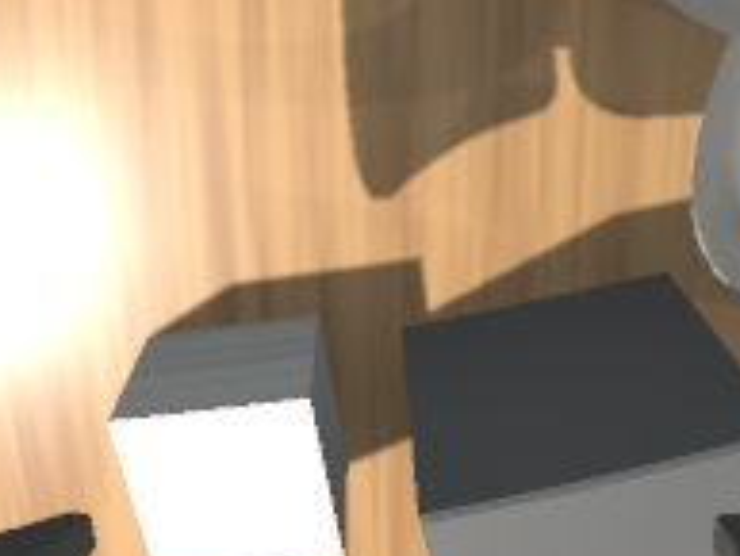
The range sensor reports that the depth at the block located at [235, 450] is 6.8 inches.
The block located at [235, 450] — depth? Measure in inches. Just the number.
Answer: 6.8
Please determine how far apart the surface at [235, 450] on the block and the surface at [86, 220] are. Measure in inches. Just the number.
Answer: 2.3
